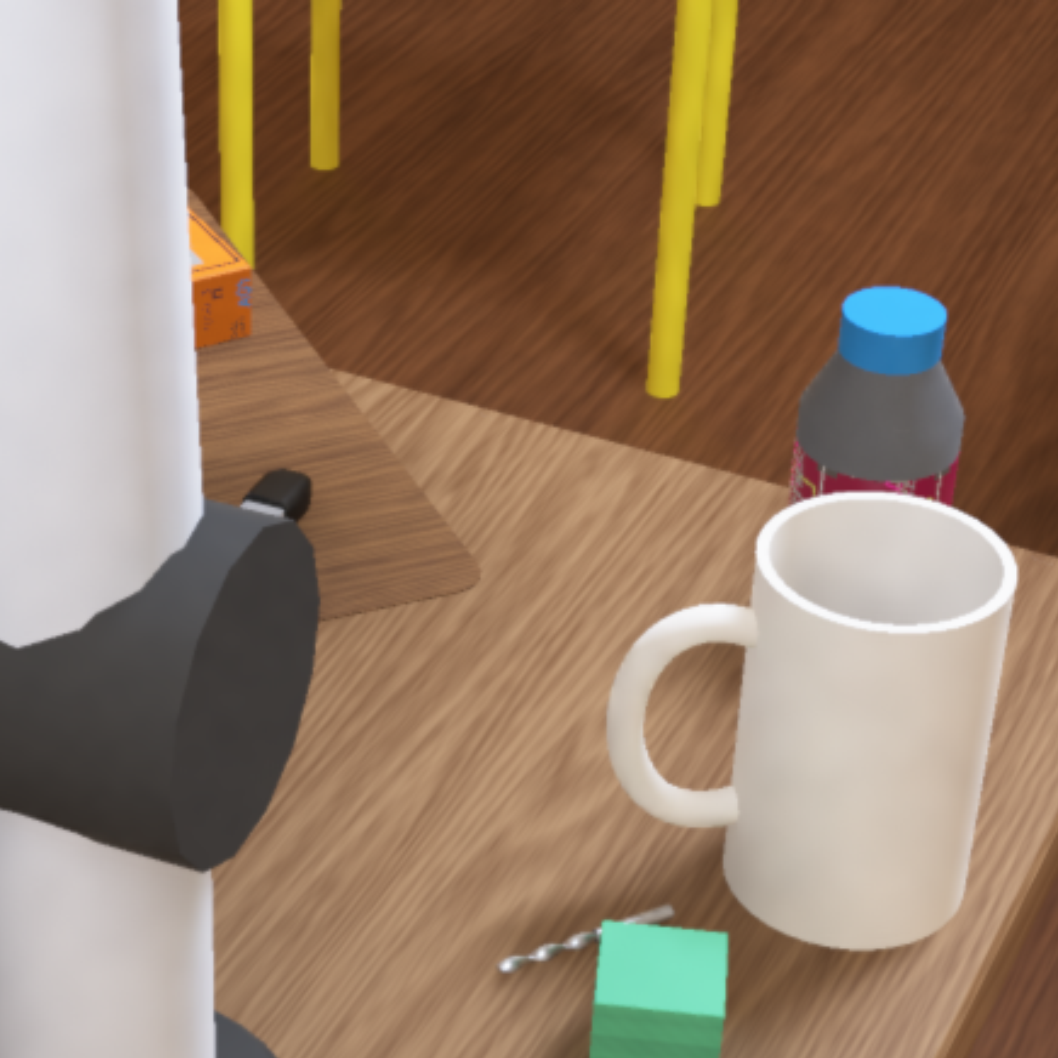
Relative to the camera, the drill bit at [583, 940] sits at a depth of 0.784 meters.
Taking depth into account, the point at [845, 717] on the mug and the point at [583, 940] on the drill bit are 0.096 meters apart.
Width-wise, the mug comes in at 0.098 meters.
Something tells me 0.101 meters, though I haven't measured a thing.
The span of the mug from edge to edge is 0.098 meters.
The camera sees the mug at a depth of 0.744 meters.
